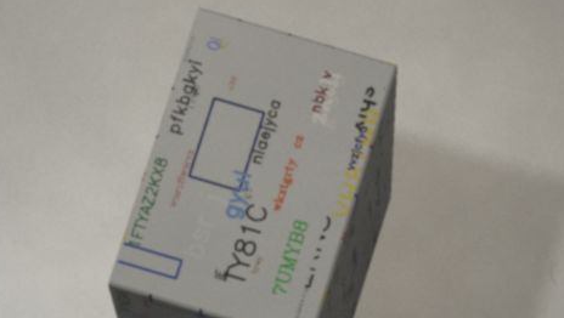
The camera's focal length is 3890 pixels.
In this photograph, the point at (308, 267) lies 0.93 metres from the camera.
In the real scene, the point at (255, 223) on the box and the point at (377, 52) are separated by 0.16 metres, point to point.
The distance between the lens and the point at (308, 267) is 0.93 metres.
